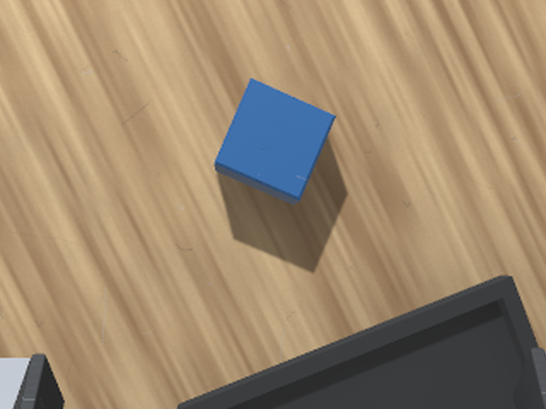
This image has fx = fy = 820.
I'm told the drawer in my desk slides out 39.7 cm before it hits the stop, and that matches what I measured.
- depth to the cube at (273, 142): 23.2 cm
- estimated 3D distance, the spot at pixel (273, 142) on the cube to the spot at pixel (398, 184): 5 cm
